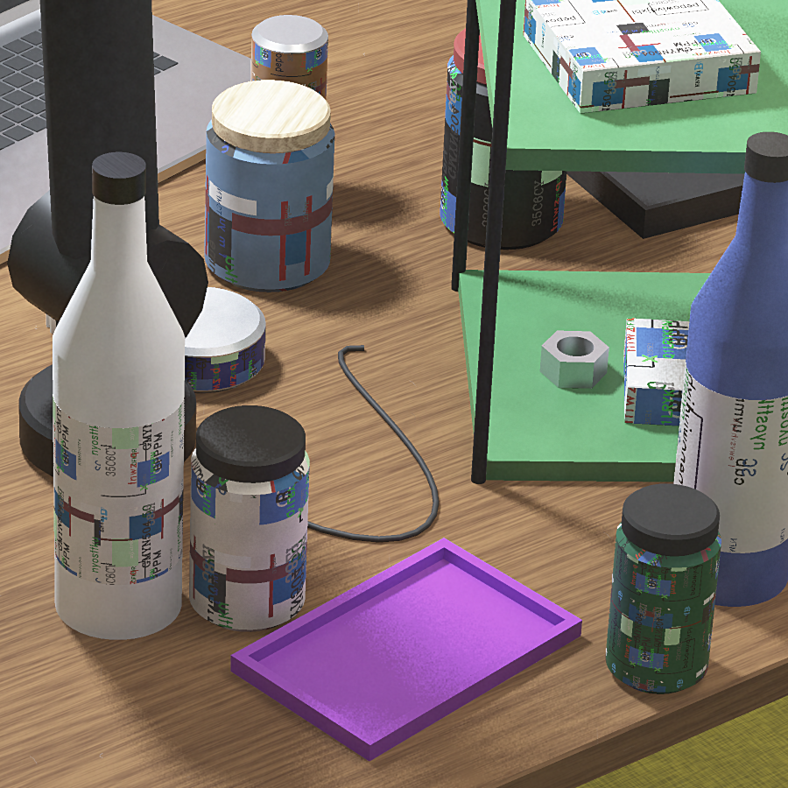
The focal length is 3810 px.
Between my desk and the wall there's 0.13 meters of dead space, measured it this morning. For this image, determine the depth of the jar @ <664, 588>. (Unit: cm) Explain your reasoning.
Actual span ≈ 6.0 cm
Edges: (612, 583), (715, 594)
Span in pixels = sqrt((715 - 612)^2 + (594 - 583)^2) = 104 px
Distance = focal length * actual span / span in pixels = 3810 * 6.0 / 104 = 219.8 cm
